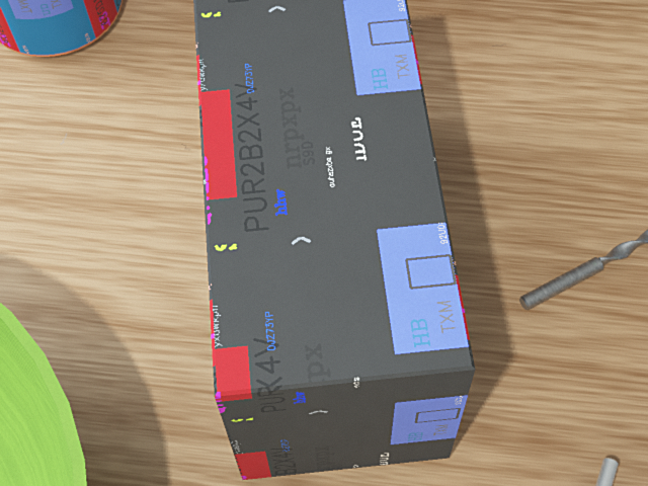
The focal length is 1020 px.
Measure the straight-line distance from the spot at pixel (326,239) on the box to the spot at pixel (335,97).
45mm
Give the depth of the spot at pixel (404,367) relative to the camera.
242mm
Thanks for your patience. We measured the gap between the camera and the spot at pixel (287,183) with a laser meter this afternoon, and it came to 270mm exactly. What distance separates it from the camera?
270mm
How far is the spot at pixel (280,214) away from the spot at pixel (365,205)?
22mm
